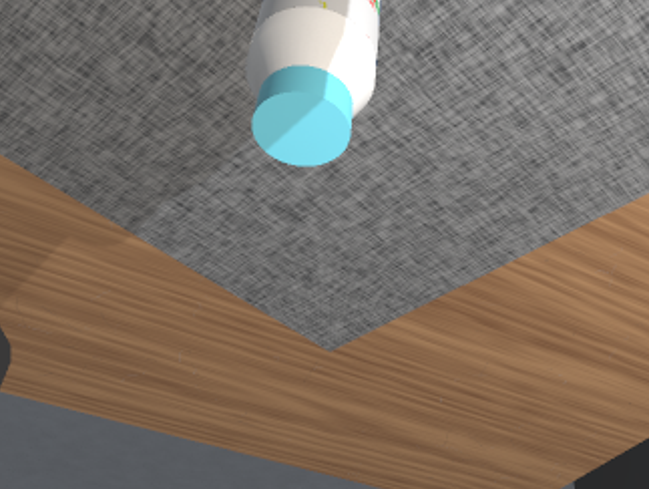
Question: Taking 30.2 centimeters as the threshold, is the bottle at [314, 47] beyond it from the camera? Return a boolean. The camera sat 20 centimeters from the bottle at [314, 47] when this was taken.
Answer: false

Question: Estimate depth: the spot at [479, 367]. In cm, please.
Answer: 42.7 centimeters

